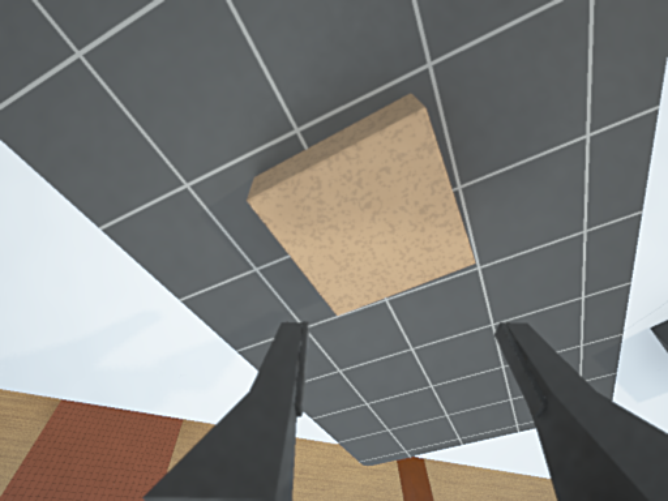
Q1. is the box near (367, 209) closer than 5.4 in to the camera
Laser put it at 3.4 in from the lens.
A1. Yes.

